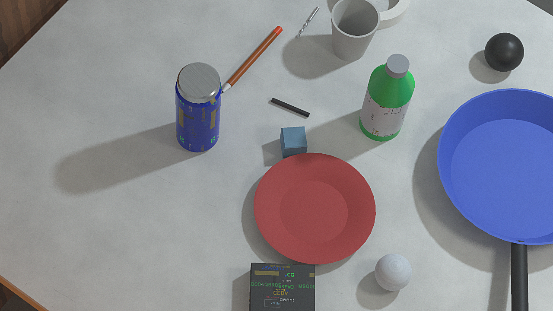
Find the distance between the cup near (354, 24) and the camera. 1.75 metres
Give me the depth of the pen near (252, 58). 1.73 metres
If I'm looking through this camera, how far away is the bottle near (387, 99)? 1.6 metres
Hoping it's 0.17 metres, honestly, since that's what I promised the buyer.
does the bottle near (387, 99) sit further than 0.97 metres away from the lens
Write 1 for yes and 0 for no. 1
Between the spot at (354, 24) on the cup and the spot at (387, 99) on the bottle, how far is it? 0.2 metres
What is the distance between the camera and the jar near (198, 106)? 1.55 metres
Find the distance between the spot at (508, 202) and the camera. 1.66 metres
